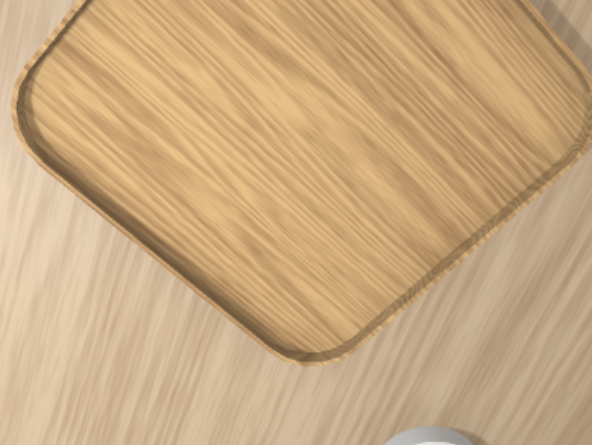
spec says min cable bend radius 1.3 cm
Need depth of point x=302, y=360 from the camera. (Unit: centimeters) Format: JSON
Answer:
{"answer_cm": 44.1}
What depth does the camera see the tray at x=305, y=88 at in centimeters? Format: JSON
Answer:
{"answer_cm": 37.5}
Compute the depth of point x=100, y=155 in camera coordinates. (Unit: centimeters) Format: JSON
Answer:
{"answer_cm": 38.8}
